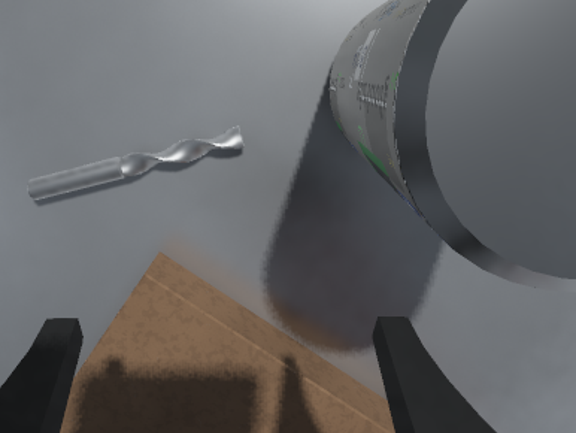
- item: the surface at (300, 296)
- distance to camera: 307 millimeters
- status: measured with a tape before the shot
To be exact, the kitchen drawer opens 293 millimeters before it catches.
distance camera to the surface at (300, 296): 307 millimeters.
